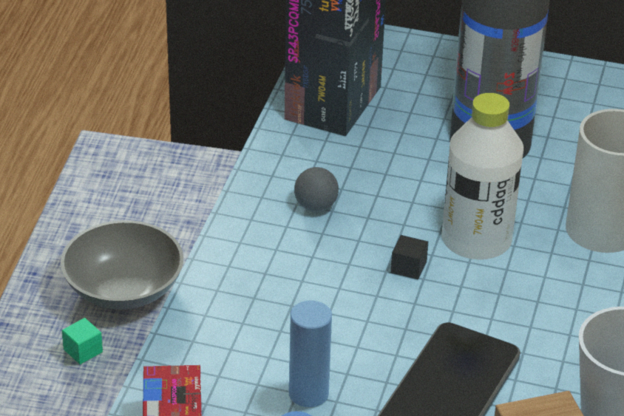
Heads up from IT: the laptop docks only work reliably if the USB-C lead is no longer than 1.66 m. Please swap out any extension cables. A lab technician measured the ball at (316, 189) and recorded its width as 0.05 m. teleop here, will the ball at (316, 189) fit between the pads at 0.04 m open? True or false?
false
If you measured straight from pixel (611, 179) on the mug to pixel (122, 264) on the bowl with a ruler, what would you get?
0.55 m
